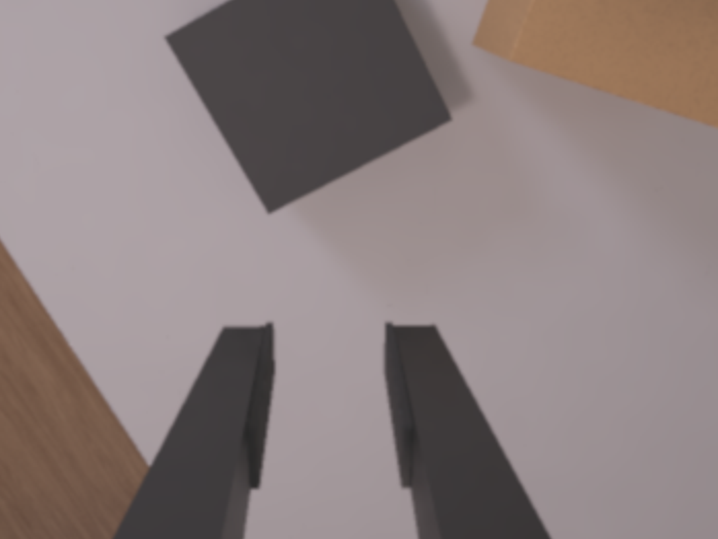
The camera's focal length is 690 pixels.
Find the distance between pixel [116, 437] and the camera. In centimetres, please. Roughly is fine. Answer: 135 centimeters
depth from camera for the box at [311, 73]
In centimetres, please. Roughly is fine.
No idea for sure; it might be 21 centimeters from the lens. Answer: 39 centimeters
